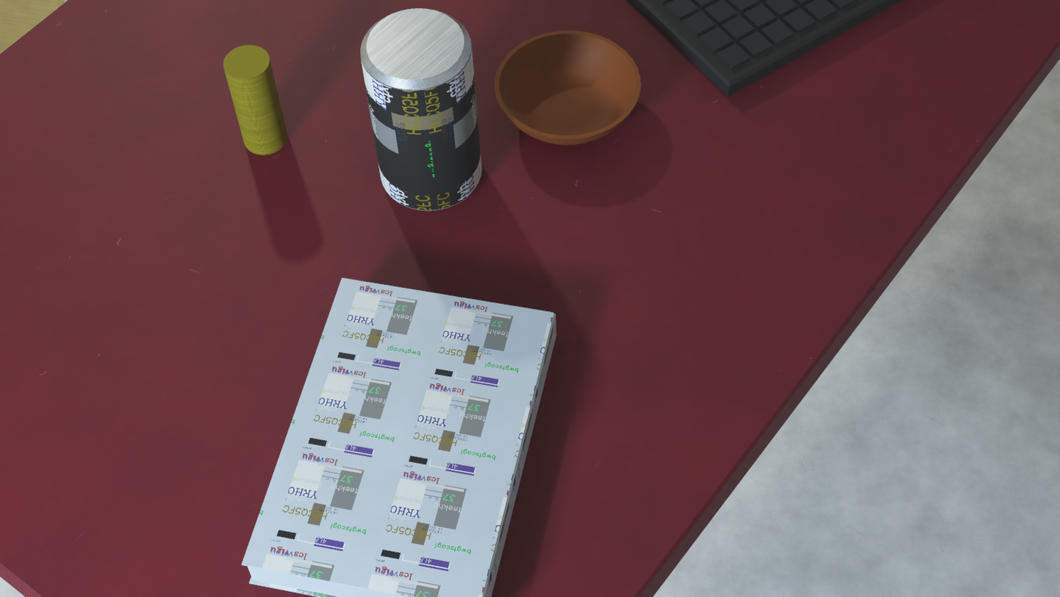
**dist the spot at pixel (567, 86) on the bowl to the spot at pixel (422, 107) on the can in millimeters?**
A straight line from the spot at pixel (567, 86) on the bowl to the spot at pixel (422, 107) on the can would be 167 millimetres long.

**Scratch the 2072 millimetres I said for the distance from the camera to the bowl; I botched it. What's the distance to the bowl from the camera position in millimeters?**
The camera sees the bowl at a depth of 1066 millimetres.

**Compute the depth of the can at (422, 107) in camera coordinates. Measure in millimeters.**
Along the camera's viewing axis, the can at (422, 107) is 928 millimetres out.

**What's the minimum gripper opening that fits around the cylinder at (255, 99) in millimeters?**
The width of the cylinder at (255, 99) is 28 millimetres.

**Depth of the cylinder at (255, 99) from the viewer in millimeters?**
The distance between the lens and the cylinder at (255, 99) is 1001 millimetres.

